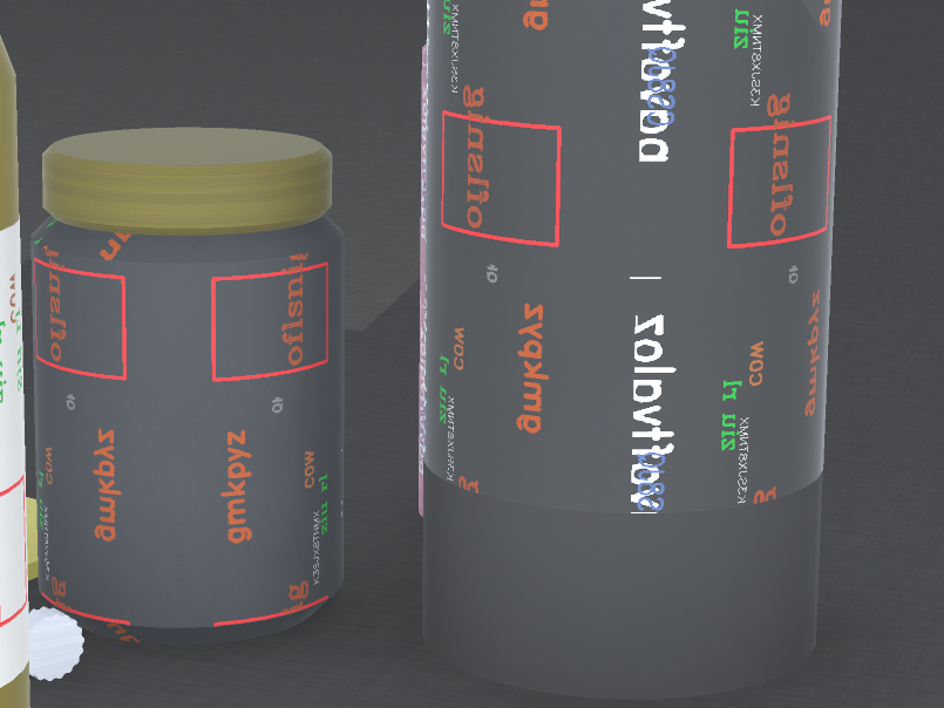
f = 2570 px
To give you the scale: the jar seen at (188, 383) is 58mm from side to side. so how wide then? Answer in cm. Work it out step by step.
Actual span = 5.8 cm (as stated)
So the width is 5.8 cm.
